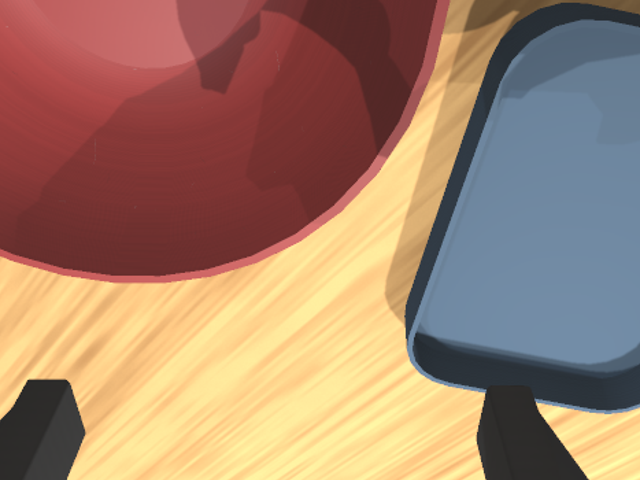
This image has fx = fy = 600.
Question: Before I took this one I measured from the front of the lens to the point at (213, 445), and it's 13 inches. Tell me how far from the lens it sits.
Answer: 13 inches

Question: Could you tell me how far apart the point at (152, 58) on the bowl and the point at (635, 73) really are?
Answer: 6.4 inches

